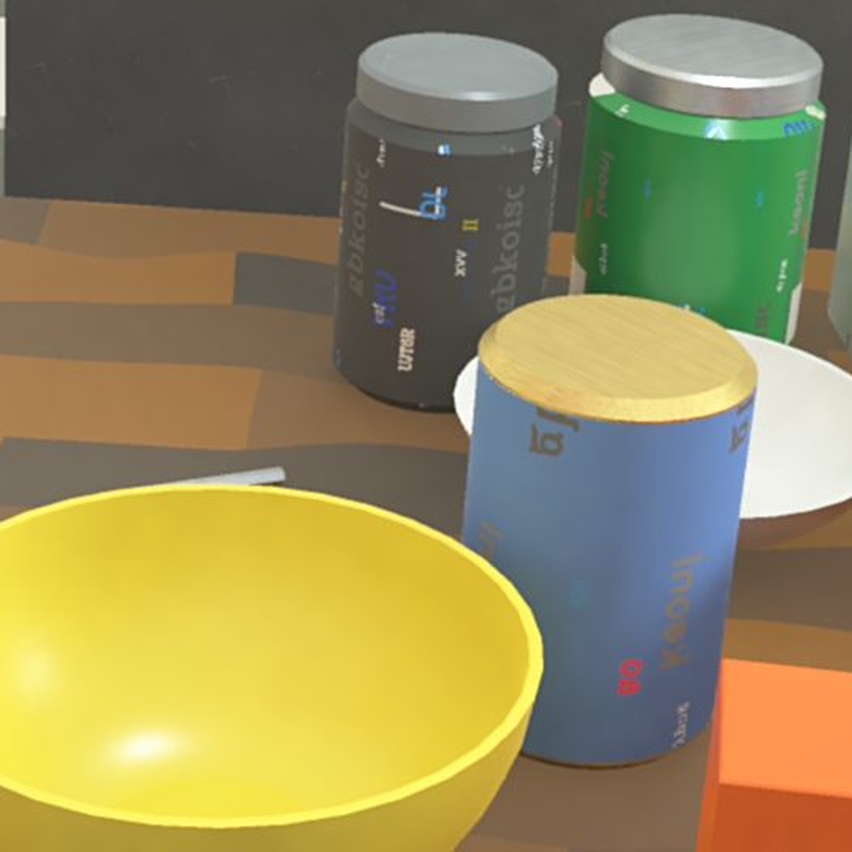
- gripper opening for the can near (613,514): 7.2 centimeters
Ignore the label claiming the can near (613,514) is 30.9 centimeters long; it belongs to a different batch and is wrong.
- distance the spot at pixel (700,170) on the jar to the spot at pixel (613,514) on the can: 24.5 centimeters
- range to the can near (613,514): 62.2 centimeters
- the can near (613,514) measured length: 12.6 centimeters
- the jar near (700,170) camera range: 84.6 centimeters
